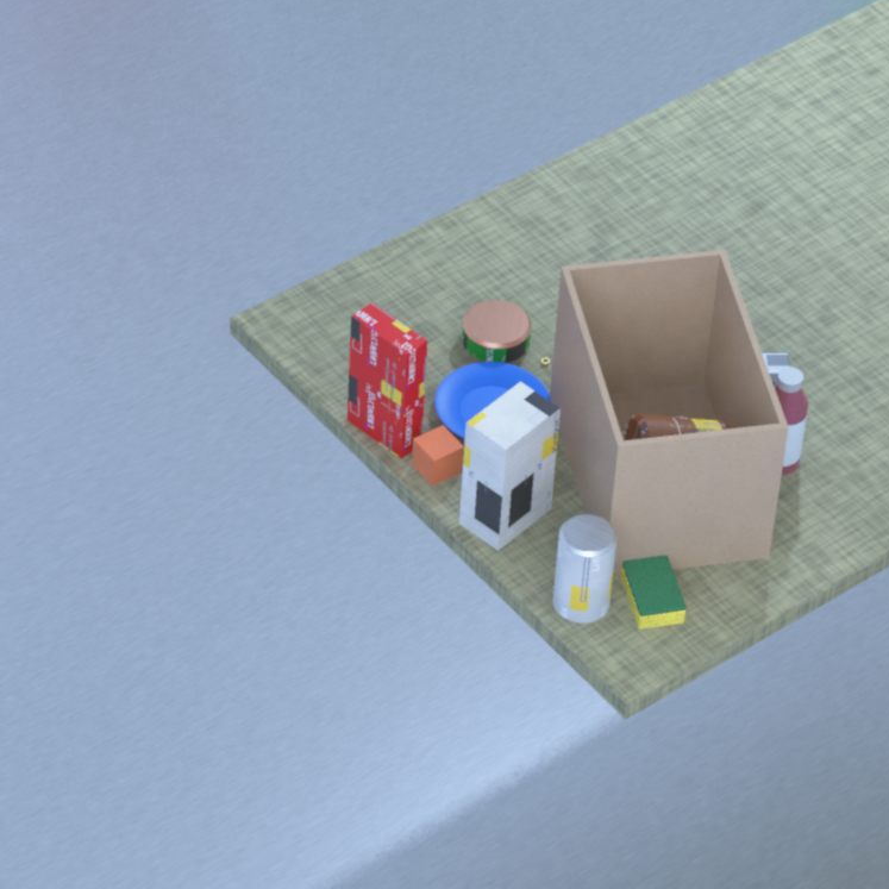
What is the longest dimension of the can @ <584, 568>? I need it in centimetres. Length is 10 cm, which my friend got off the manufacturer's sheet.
10 cm.
